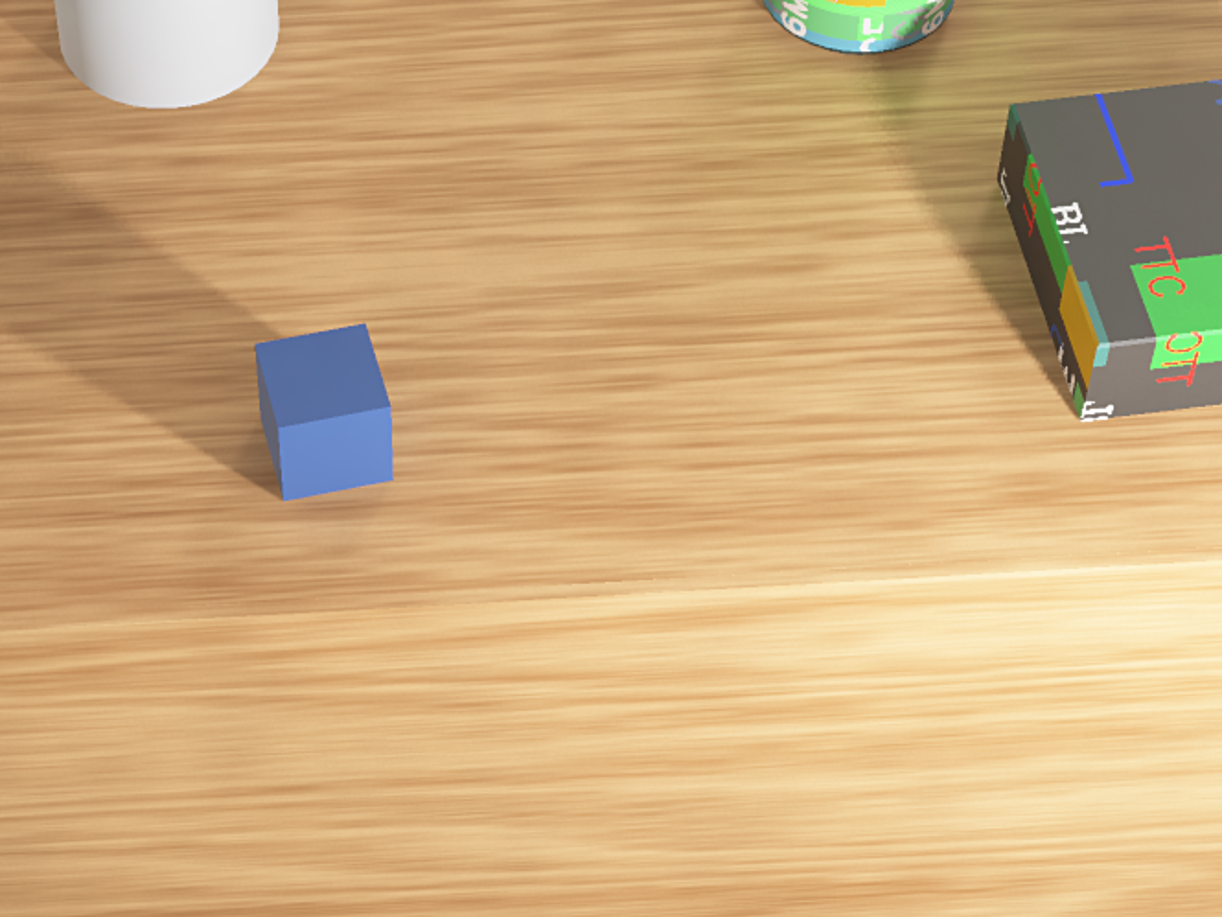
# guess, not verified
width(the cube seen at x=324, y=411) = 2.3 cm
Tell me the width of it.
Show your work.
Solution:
Distance ≈ 80.1 cm
Endpoints: (263, 423), (388, 399)
Size in the image = √((388 − 263)² + (423 − 399)²) = 127 px
Focal length ≈ 3370 px
Real size = distance × size in the image ÷ focal length = 80.1 × 127 ÷ 3370 = 3.0 cm
